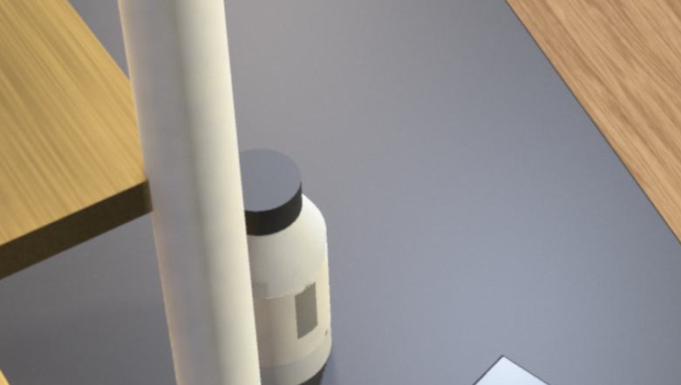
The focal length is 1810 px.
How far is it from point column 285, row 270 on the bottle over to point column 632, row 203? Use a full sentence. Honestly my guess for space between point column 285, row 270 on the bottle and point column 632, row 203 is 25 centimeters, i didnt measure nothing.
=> The 3D distance between point column 285, row 270 on the bottle and point column 632, row 203 comes to 18 centimeters.
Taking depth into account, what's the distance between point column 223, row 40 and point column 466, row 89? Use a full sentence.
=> The straight-line distance between point column 223, row 40 and point column 466, row 89 is 48 centimeters.
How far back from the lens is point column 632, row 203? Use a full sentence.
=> Point column 632, row 203 has a depth from the camera of 75 centimeters.
